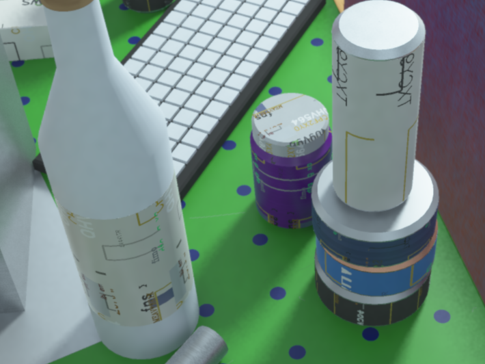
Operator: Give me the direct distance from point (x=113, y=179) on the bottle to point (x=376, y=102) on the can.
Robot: 157 mm.
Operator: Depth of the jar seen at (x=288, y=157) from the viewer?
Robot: 723 mm.
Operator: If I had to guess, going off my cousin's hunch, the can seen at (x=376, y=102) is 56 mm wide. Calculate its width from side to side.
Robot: 52 mm.
